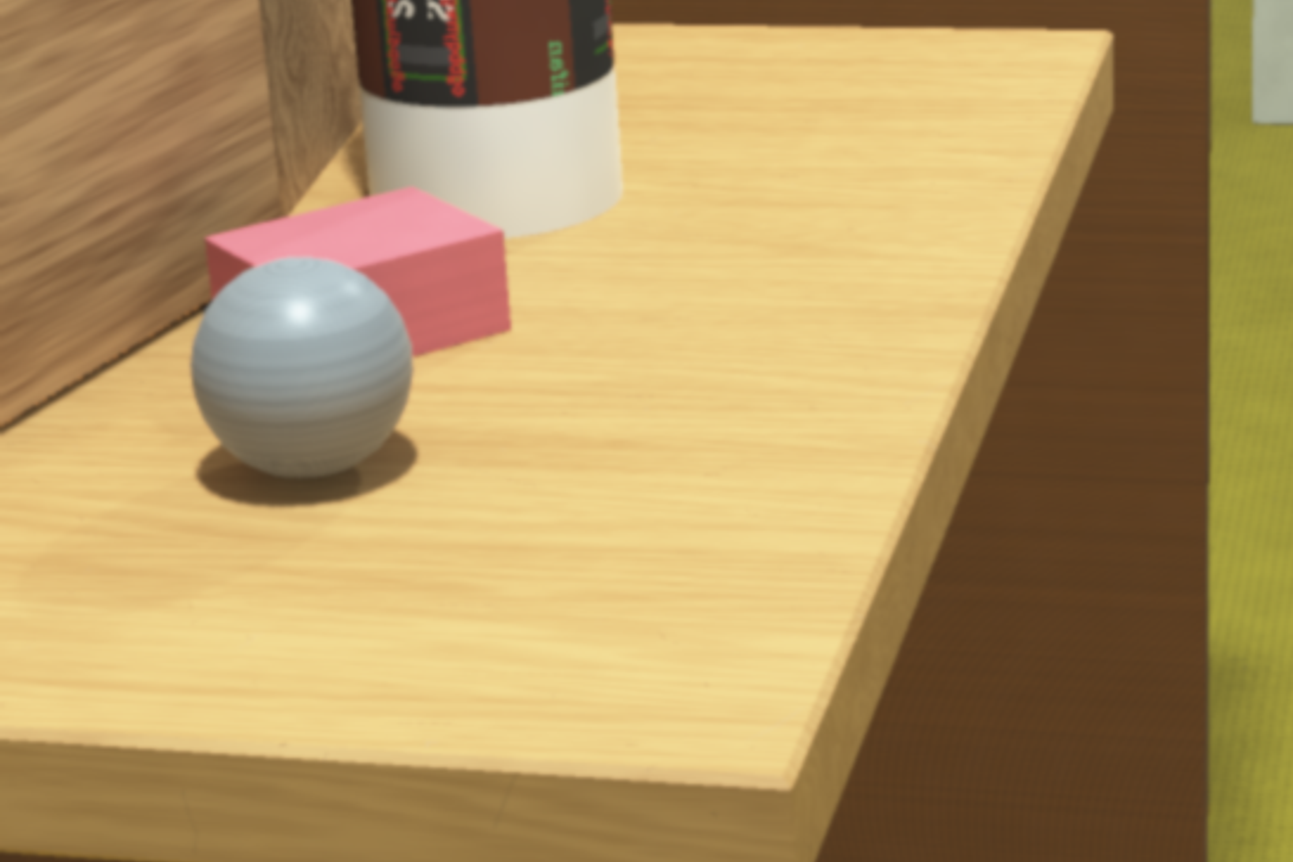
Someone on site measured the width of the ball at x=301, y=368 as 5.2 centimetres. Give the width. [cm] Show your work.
Physical size ~ 5.2 cm (your figure)
Answer: 5.2 cm
